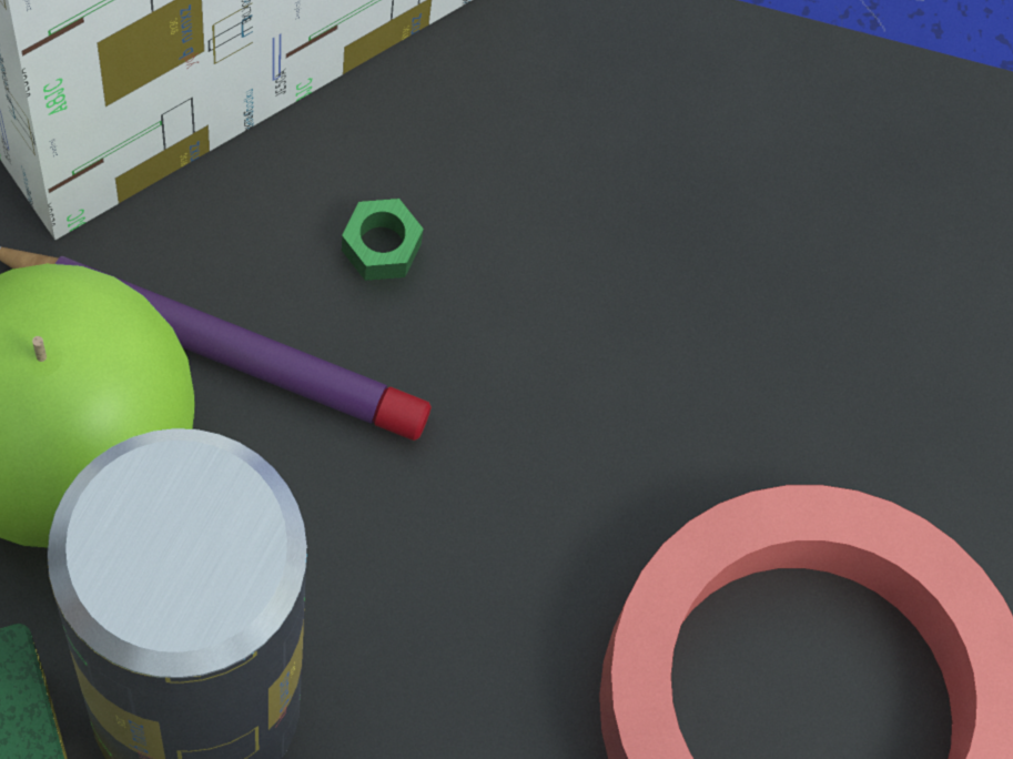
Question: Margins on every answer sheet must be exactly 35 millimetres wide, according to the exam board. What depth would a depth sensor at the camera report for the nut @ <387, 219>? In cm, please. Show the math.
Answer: Real size ≈ 2.2 cm
Endpoints: (342, 242), (422, 236)
Size in the image = √((422 - 342)² + (242 - 236)²) = 80 px
Focal length ≈ 2430 px
Distance = focal length × real size / size in the image = 2430 × 2.2 / 80 = 66.8 cm
